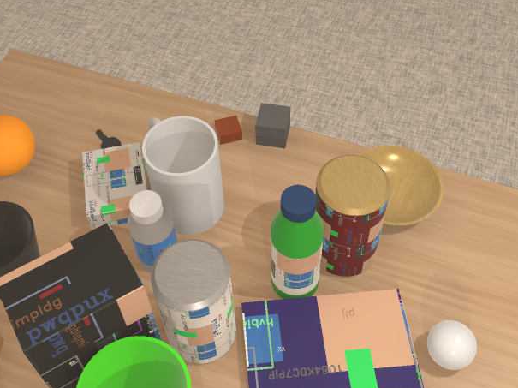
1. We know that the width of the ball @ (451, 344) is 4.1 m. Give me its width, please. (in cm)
It looks closer to 4.1 centimeters, so I'd double-check that 4.1 m.
